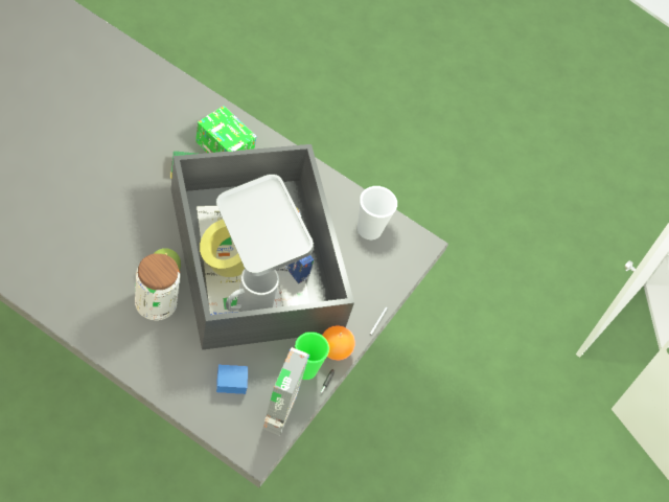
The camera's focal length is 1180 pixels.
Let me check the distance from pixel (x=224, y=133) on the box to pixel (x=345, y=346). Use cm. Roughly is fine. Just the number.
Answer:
57
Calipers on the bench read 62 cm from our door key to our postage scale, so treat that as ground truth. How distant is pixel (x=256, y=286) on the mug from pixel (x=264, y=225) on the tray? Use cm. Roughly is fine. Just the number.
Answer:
13
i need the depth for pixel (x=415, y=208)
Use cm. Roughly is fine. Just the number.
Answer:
341
